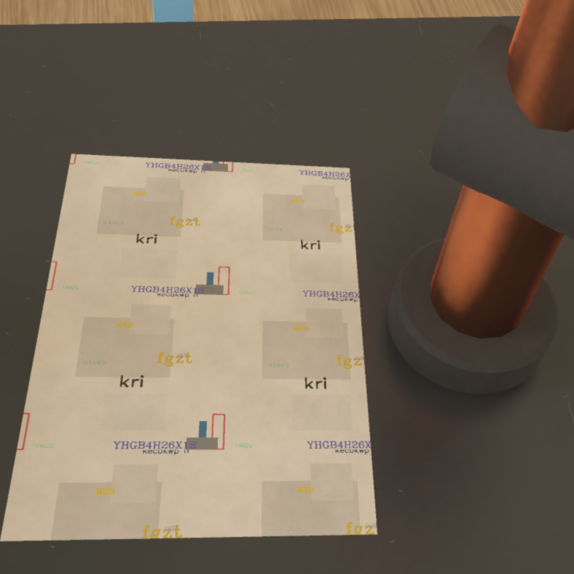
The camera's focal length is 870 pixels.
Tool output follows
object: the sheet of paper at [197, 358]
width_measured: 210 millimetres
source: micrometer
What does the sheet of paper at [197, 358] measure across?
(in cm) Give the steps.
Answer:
Physical size ≈ 21.0 cm (as stated)
No estimate is needed, so the answer is 21.0 cm.
